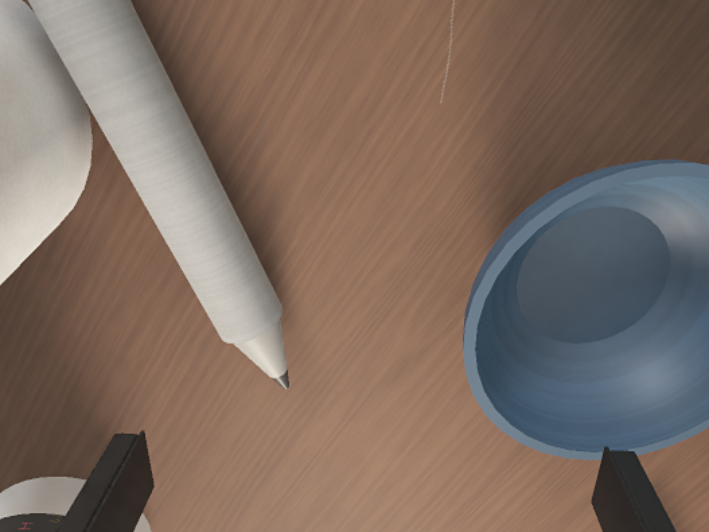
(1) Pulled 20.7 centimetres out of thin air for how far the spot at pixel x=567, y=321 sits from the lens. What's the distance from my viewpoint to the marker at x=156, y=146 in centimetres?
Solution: 13.6 cm
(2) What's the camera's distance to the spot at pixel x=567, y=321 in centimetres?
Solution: 17.9 cm
